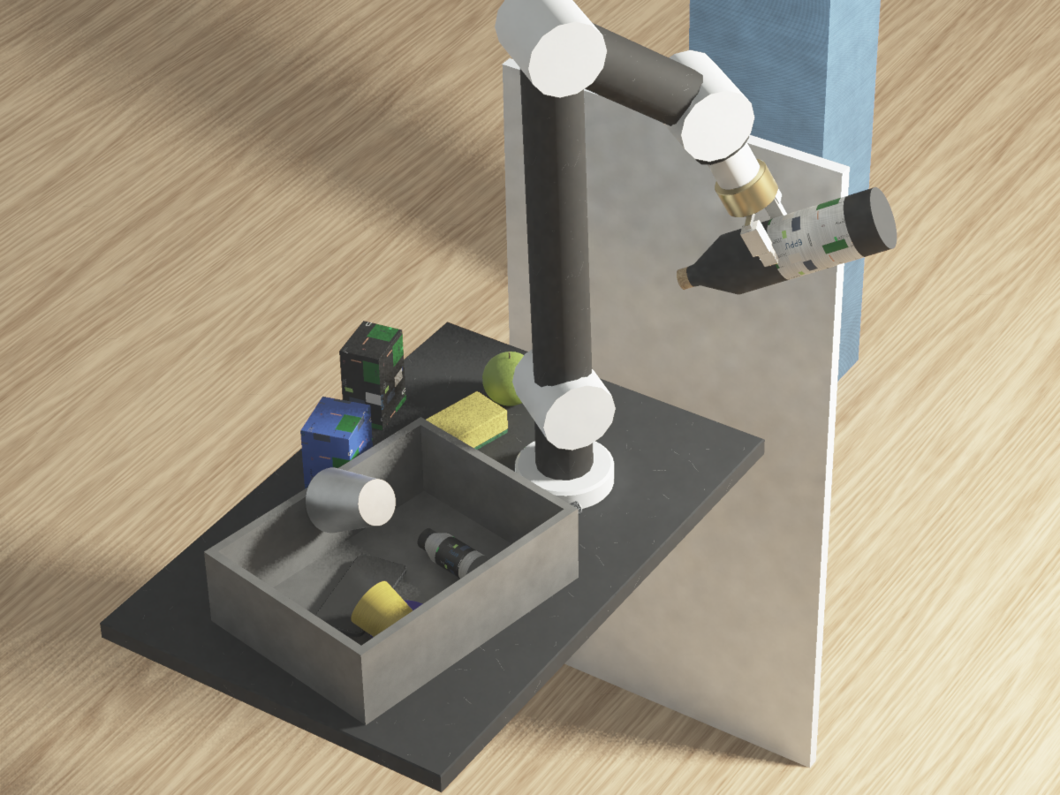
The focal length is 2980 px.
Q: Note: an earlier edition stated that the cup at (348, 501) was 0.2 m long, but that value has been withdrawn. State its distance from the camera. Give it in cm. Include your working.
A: Physical size ≈ 12.4 cm
Endpoints: (306, 500), (395, 500)
Size in the image = 395 - 306 = 89 px
Depth = focal length * physical size / size in the image = 2980 * 12.4 / 89 = 415.2 cm
